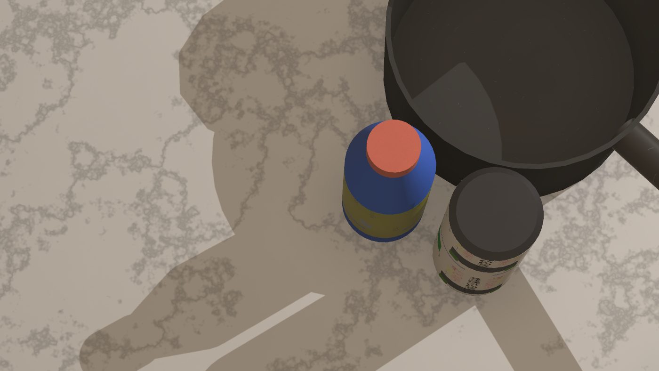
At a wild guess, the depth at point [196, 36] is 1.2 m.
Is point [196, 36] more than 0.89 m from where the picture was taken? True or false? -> true
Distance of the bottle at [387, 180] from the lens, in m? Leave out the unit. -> 0.92
